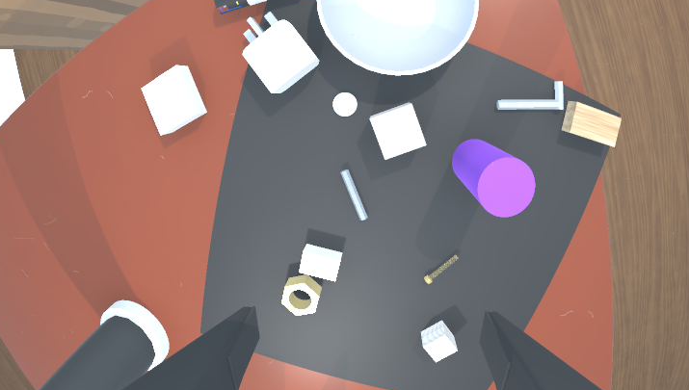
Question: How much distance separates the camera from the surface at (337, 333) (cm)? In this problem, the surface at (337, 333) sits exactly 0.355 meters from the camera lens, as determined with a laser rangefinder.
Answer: 35.5

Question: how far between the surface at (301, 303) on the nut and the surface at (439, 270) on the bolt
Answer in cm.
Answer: 13.1

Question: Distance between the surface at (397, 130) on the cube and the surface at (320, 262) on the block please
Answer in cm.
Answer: 12.9

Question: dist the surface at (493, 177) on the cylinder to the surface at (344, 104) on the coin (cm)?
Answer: 13.5

